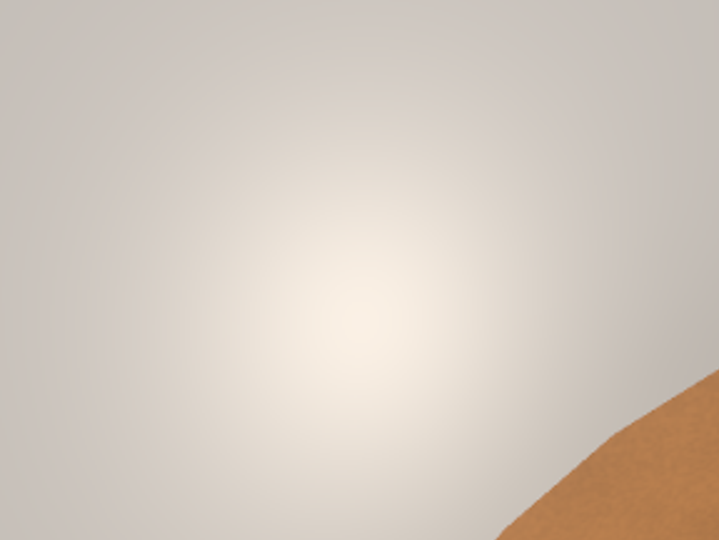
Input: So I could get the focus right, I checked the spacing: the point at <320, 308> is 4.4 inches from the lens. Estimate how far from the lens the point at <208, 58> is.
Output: 4.1 inches
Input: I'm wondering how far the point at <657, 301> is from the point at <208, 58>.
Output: 2 inches
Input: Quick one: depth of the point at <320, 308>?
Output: 4.4 inches
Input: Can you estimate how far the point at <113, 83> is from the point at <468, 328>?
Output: 1.7 inches
